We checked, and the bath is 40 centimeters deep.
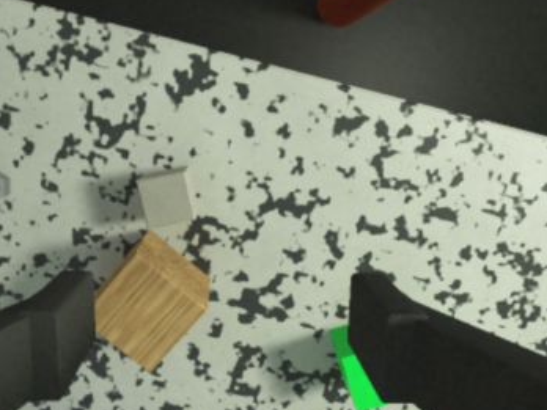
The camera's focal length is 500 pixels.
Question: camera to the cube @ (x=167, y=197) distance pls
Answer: 25.7 centimeters.

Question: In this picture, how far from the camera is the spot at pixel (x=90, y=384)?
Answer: 30.3 centimeters.

